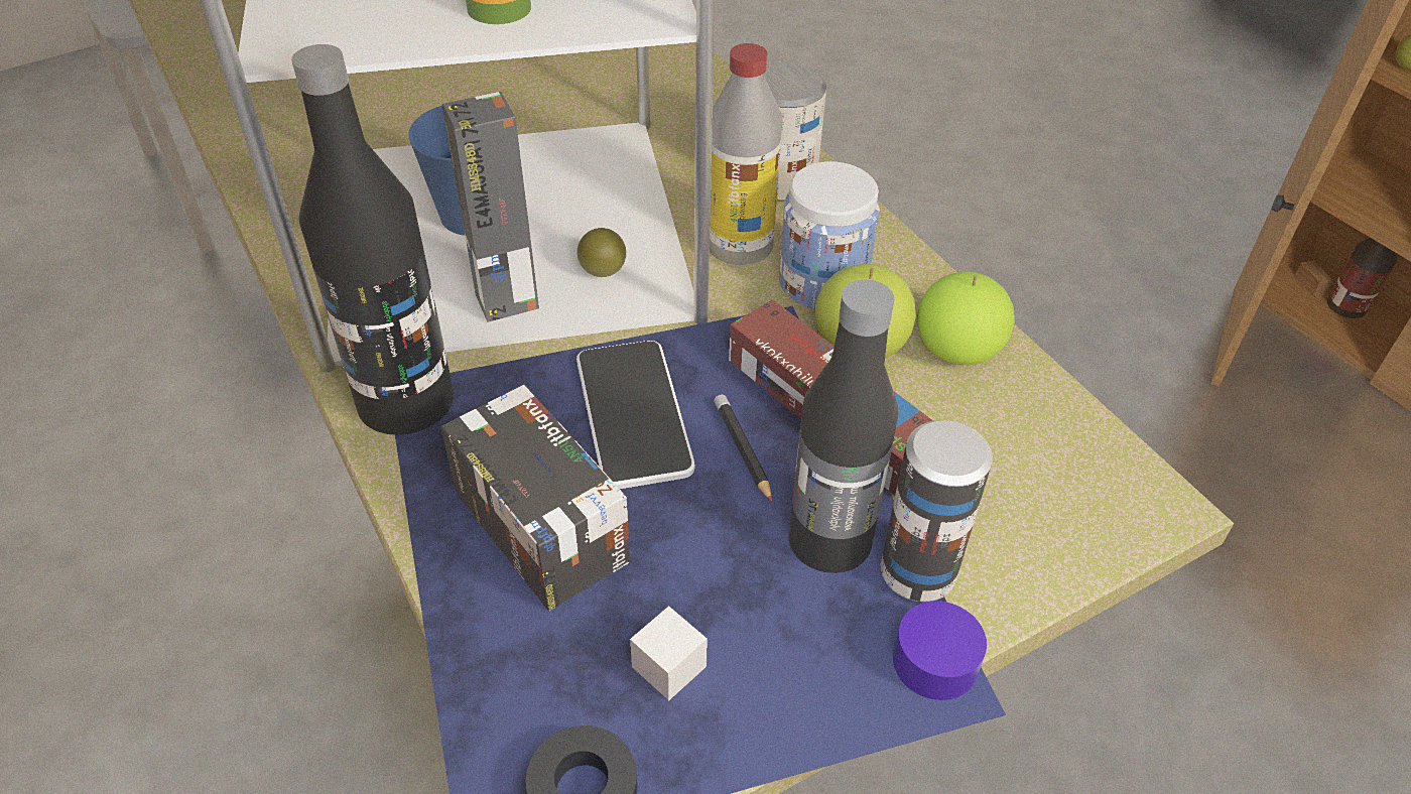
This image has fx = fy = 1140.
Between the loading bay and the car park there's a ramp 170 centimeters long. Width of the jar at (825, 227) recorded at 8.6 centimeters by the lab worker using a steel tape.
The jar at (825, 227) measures 8.6 centimeters across.
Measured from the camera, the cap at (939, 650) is 82.2 centimeters away.
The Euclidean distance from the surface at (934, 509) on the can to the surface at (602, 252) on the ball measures 45.5 centimeters.
